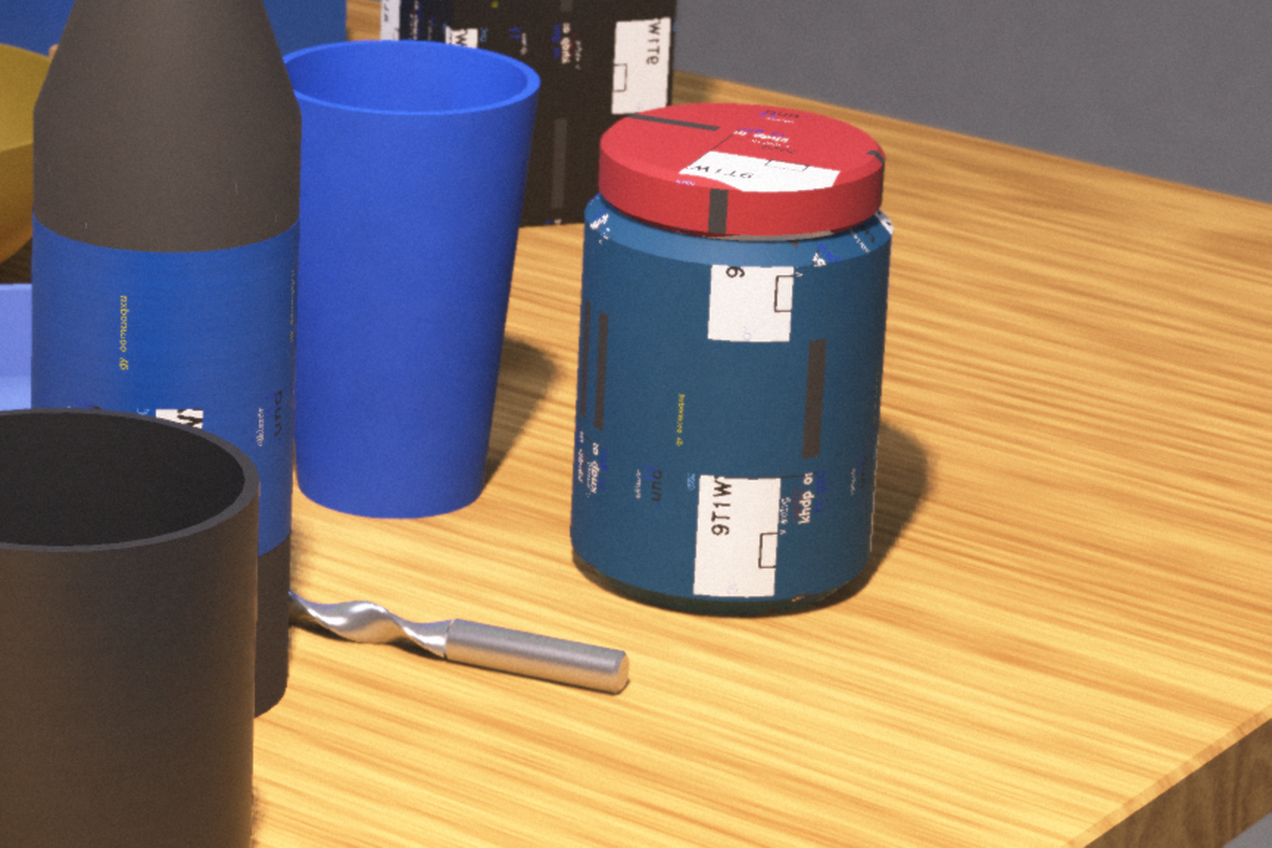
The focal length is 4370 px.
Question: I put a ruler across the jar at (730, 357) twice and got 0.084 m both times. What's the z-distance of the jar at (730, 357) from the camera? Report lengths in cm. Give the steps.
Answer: Real span ≈ 8.4 cm (as stated)
Opposite edges: (579, 349), (882, 368)
Span in the image = √((882 − 579)² + (368 − 349)²) = 304 px
Depth = focal length × real span / span in the image = 4370 × 8.4 / 304 = 120.8 cm
